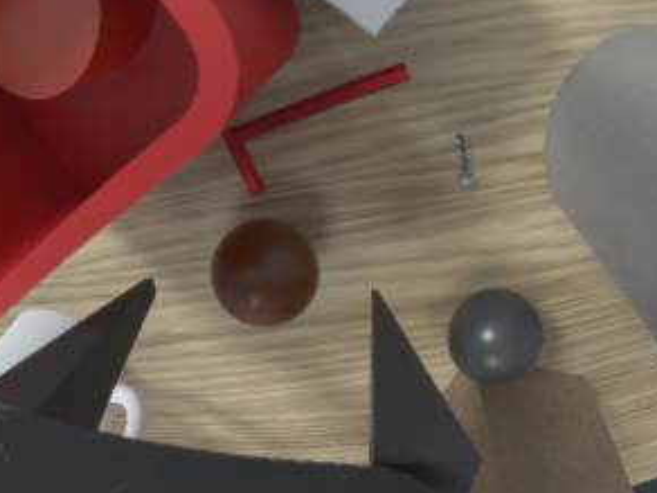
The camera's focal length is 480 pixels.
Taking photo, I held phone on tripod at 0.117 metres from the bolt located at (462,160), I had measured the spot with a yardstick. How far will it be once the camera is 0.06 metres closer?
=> 0.057 metres.
